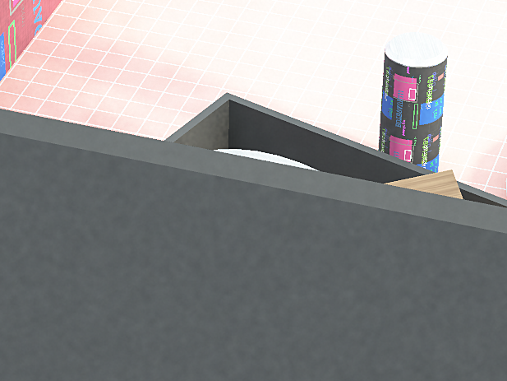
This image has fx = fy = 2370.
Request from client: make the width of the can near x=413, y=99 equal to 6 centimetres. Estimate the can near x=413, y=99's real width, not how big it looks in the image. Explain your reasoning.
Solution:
Depth ≈ 199.4 cm
Opposite edges: (381, 98), (442, 103)
Apparent size = √((442 − 381)² + (103 − 98)²) = 61 px
Physical size = depth × apparent size ÷ focal length = 199.4 × 61 ÷ 2370 = 5.1 cm
